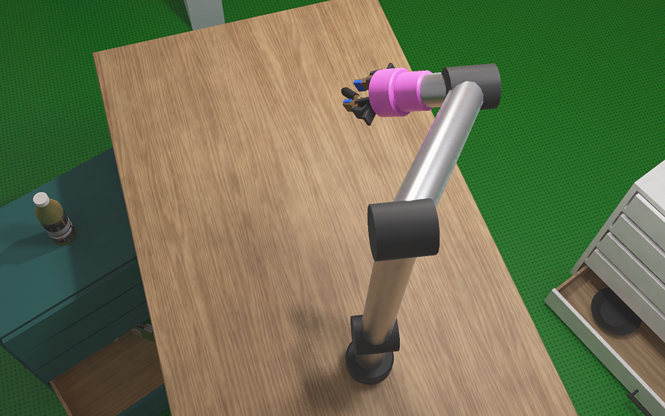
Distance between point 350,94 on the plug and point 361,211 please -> approximately 364 mm
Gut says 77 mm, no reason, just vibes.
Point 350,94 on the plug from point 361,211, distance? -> approximately 364 mm
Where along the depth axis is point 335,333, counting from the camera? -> approximately 1376 mm
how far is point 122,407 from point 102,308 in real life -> approximately 335 mm
